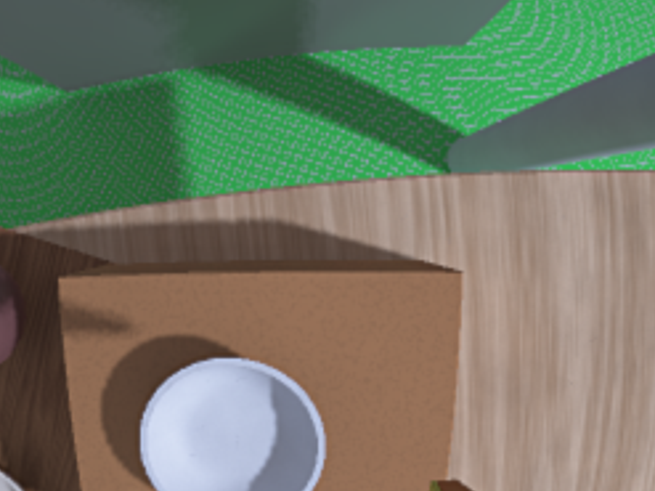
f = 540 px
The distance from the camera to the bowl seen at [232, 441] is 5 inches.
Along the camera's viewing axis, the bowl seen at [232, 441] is 5 inches out.
